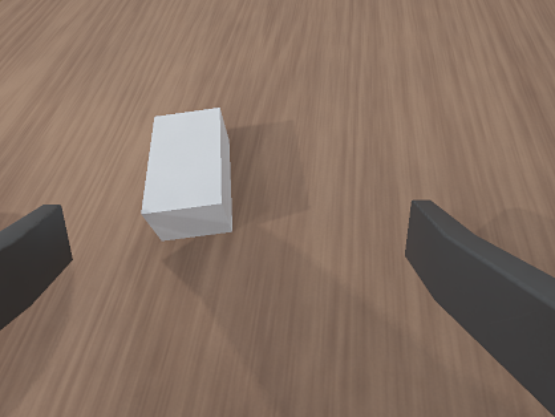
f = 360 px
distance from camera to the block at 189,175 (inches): 5
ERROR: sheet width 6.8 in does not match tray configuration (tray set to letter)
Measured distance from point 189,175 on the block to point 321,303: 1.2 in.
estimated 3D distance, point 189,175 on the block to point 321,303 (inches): 1.2
